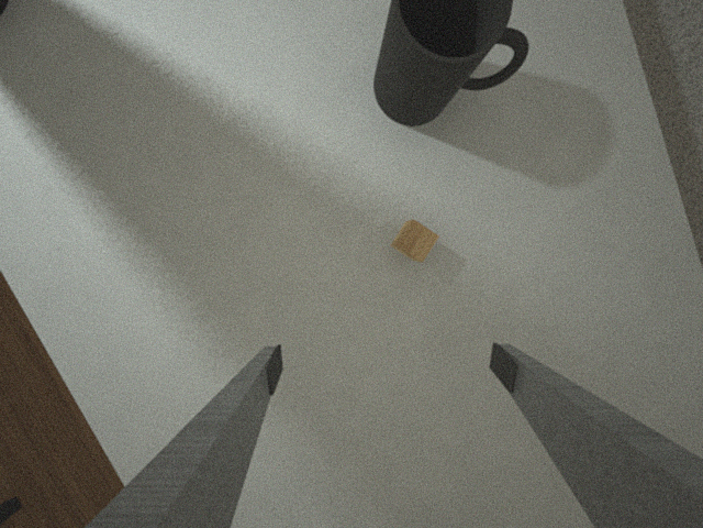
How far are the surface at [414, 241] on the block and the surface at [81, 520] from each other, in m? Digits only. 1.752
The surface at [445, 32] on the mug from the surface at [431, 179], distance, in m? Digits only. 0.129
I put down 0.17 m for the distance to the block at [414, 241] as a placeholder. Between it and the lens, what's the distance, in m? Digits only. 0.255
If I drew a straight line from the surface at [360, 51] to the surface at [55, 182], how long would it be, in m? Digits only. 0.333
